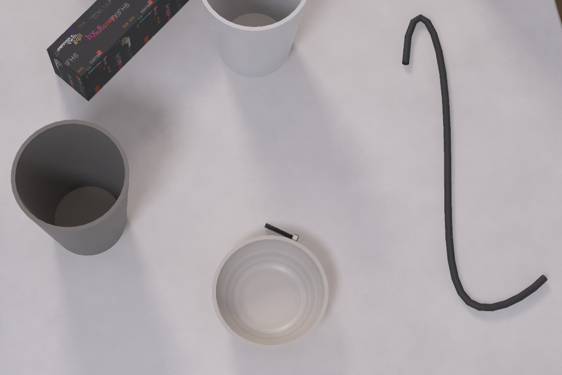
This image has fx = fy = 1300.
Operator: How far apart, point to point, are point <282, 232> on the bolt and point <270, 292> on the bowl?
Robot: 4.7 cm.
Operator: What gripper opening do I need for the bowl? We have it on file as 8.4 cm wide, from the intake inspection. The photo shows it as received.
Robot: 8.4 cm.
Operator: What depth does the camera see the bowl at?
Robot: 96.2 cm.
